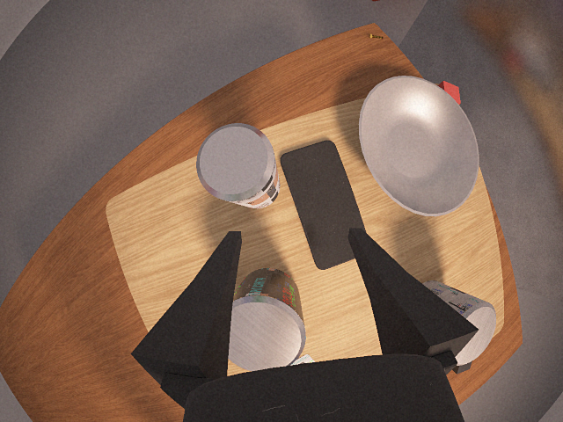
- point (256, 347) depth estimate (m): 0.167
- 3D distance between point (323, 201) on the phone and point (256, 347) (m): 0.171
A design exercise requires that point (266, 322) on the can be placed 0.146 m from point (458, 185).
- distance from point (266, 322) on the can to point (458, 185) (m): 0.275
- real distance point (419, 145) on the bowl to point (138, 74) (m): 1.542
